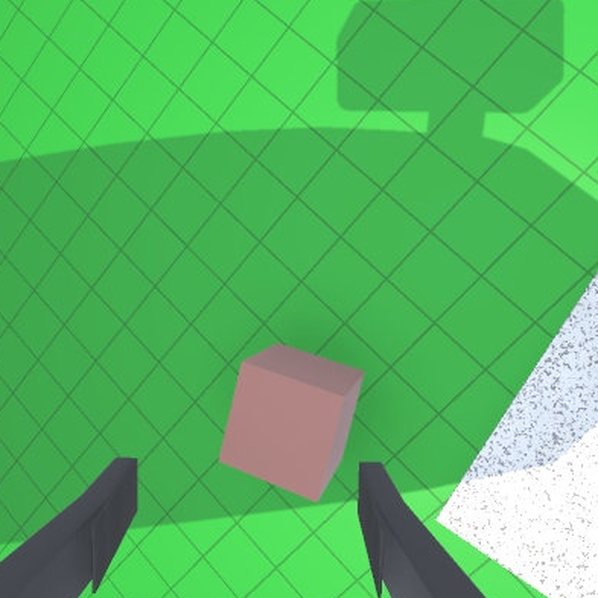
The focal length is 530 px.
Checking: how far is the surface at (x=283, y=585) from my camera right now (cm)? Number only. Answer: 26.2
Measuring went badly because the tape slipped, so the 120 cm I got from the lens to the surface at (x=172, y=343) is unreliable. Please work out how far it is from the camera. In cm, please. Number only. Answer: 26.9
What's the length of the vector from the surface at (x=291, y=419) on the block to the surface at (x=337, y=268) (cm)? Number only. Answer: 7.1
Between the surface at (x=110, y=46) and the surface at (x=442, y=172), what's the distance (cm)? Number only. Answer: 18.2
